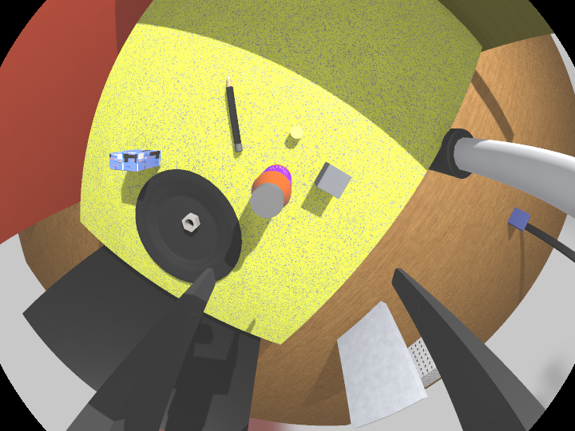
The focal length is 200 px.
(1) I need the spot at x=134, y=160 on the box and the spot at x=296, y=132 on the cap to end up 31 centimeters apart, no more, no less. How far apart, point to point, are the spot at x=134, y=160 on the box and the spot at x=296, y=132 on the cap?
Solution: 23.1 centimeters
